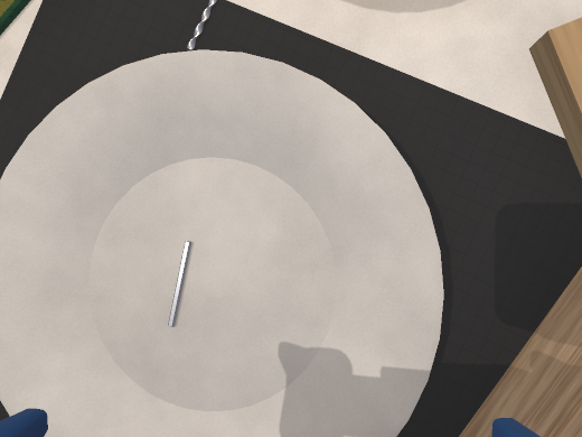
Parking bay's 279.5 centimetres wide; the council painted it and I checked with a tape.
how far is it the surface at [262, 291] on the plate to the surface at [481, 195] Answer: ~11.5 centimetres
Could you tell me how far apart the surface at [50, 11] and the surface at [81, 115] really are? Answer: ~6.9 centimetres
